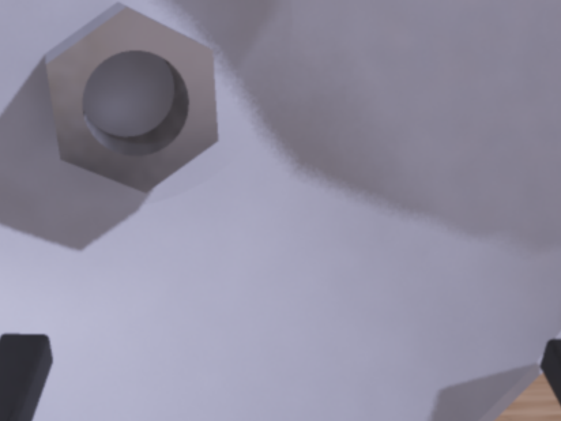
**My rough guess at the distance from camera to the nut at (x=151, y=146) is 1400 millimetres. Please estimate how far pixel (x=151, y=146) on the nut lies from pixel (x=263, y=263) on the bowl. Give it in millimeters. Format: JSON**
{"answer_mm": 40}

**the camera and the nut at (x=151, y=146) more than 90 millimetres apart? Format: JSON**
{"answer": true}

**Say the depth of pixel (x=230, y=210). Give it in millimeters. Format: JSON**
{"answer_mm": 165}

